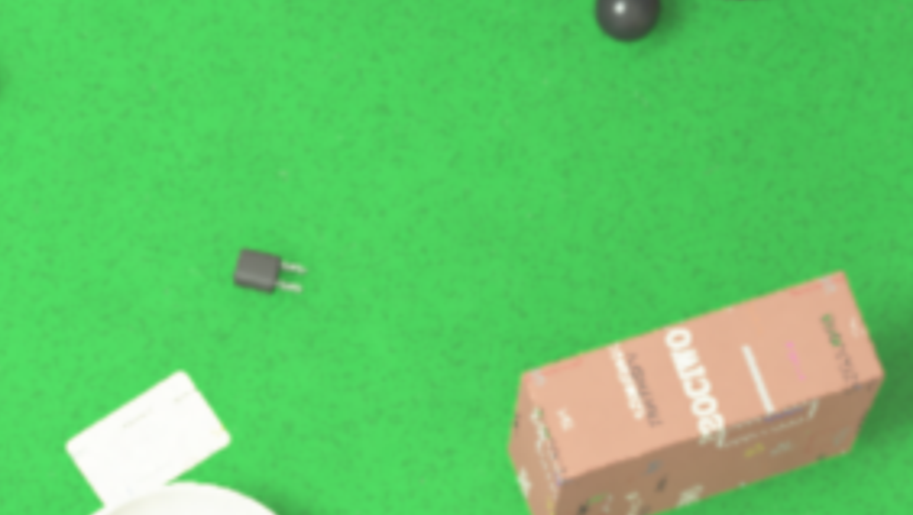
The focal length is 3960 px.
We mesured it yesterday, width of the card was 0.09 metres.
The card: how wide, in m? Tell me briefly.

0.09 metres

